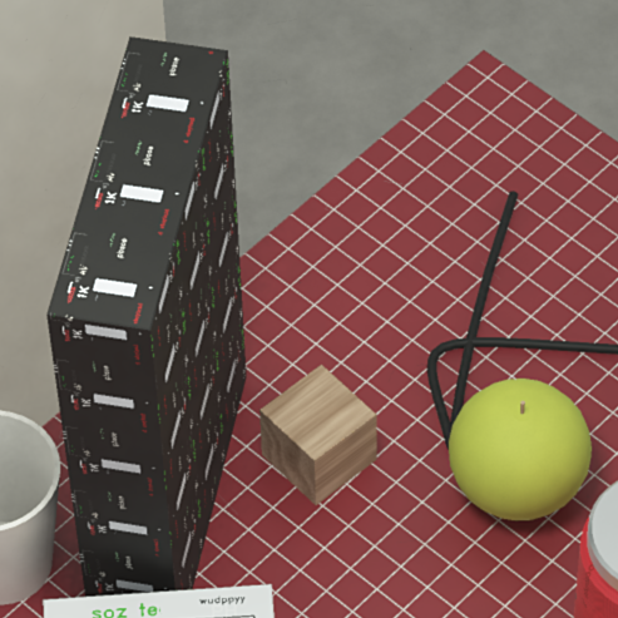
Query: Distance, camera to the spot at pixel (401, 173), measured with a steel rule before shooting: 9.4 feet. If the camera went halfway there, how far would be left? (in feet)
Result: 4.7 feet
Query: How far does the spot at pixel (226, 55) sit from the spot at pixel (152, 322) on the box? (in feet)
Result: about 0.8 feet
